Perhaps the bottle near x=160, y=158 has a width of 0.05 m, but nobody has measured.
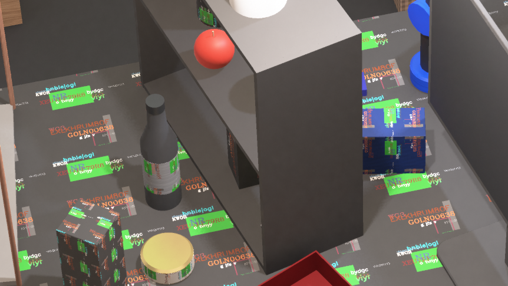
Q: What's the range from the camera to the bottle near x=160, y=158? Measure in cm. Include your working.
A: Real size ≈ 5.9 cm
Opposite edges: (140, 153), (177, 150)
Size in the image = √((177 - 140)² + (153 - 150)²) = 37 px
Focal length ≈ 2590 px
Depth = focal length × real size / size in the image = 2590 × 5.9 / 37 = 413.0 cm
